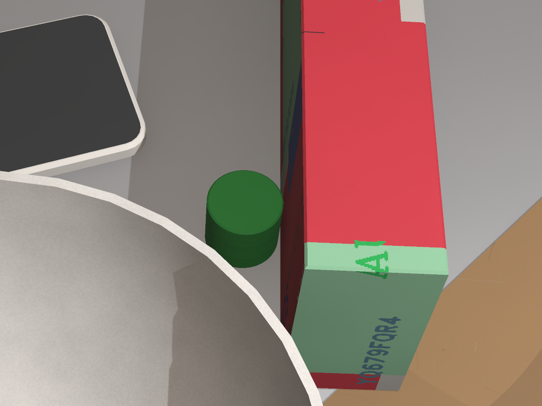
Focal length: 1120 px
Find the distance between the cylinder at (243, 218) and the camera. 39 cm
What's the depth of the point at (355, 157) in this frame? 33.4 cm
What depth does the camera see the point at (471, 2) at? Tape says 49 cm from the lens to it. 49 cm
